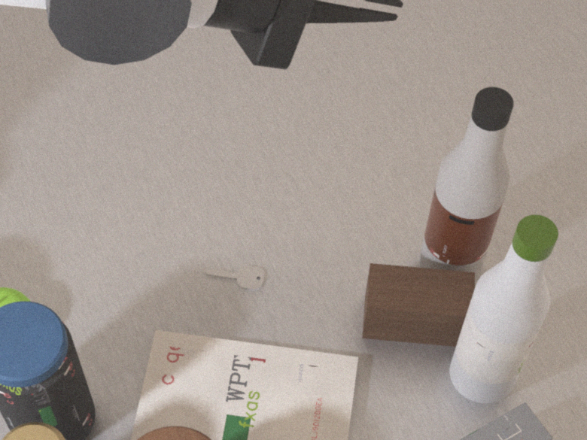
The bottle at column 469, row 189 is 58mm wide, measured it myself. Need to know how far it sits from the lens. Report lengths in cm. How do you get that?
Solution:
True size ~ 5.8 cm (your figure)
Endpoints: (439, 172), (507, 188)
Size in pixels = sqrt((507 - 439)**2 + (188 - 172)**2) = 70 px
Focal length ~ 1110 px
Depth = focal length * true size / size in pixels = 1110 * 5.8 / 70 = 92.0 cm
